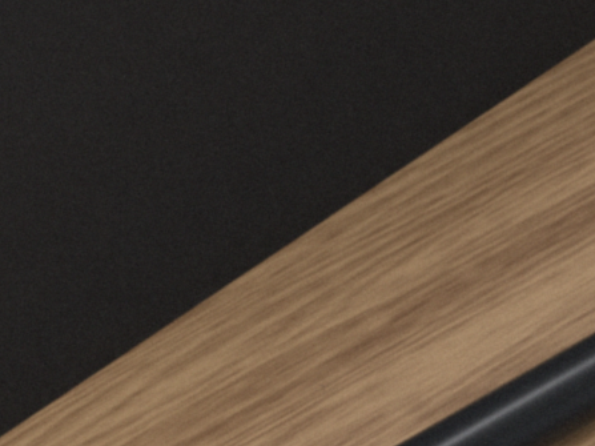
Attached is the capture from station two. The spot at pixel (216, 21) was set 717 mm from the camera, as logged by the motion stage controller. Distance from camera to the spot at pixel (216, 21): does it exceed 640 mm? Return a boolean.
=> true
